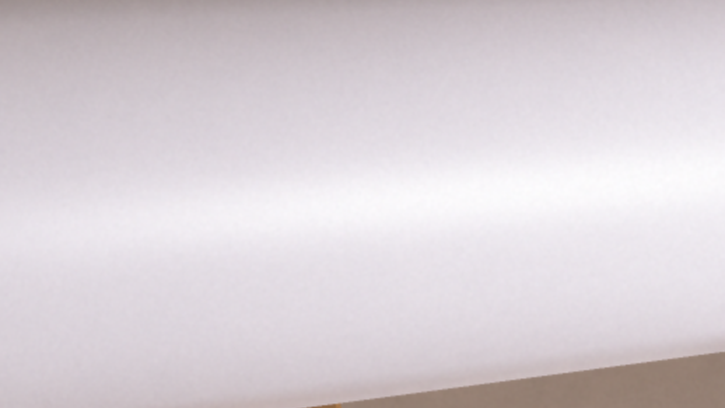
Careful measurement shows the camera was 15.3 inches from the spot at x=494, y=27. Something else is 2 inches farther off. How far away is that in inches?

17.3 inches

